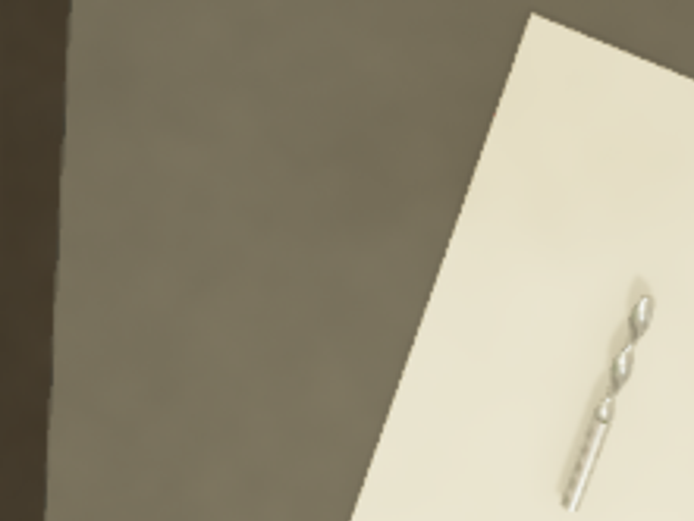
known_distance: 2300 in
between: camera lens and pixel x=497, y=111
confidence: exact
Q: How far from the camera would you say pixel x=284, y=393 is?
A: about 13.6 in
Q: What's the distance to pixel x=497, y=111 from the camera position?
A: That 2300 in doesn't fit this picture. I'd estimate 12.1 in.
